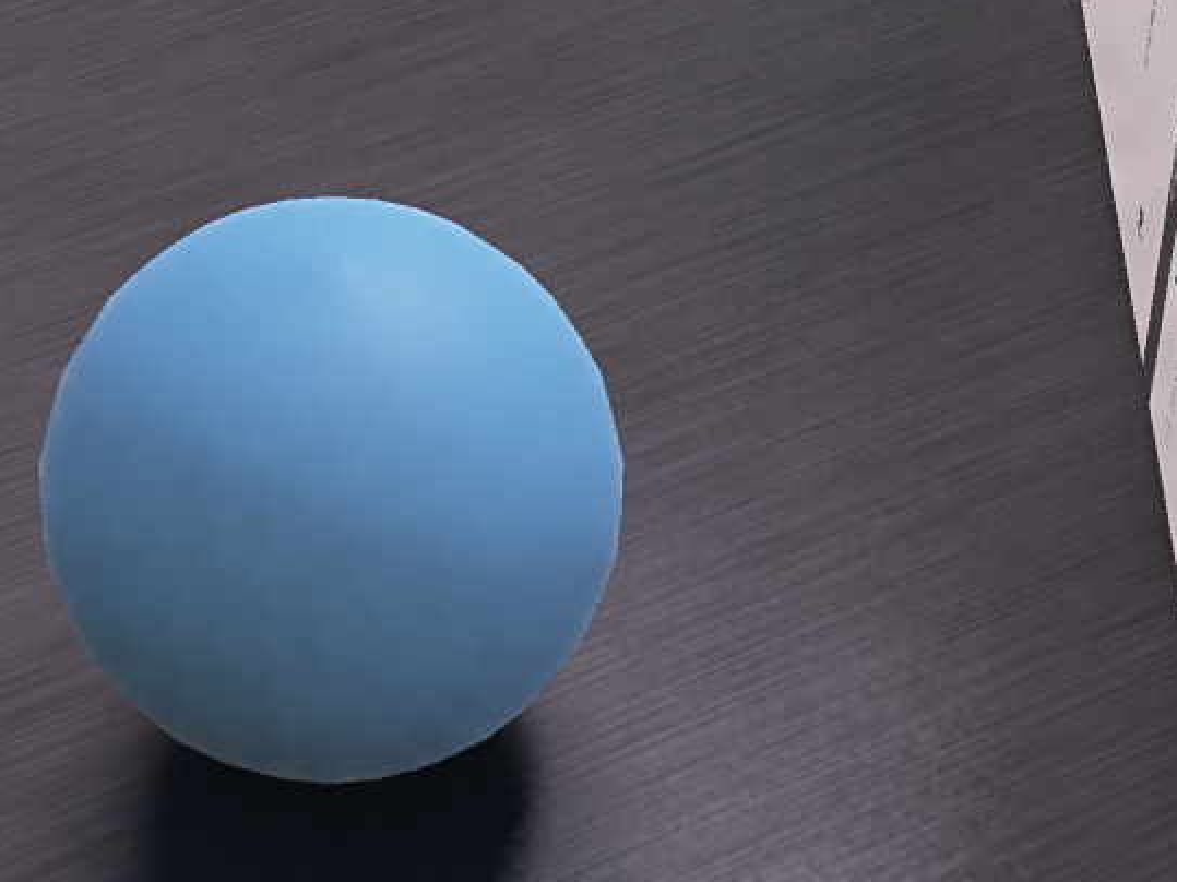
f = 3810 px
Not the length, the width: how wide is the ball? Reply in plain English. I'd estimate 6.4 centimetres.
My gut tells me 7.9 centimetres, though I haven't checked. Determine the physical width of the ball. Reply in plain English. Roughly 6.4 centimetres.
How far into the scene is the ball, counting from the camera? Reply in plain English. About 40.4 centimetres from the camera.
